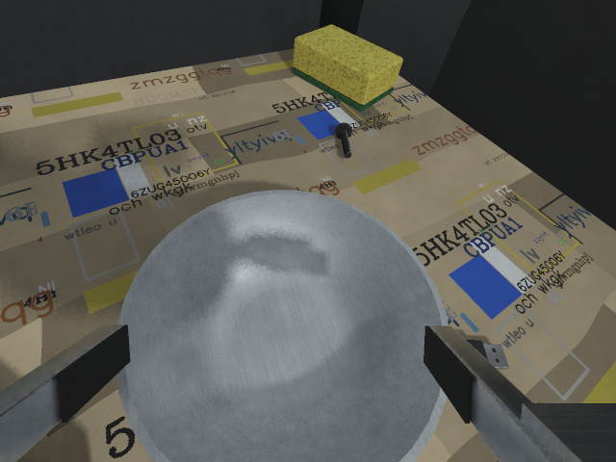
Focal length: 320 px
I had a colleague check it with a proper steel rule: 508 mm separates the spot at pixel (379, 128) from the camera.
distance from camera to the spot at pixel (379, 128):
508 mm
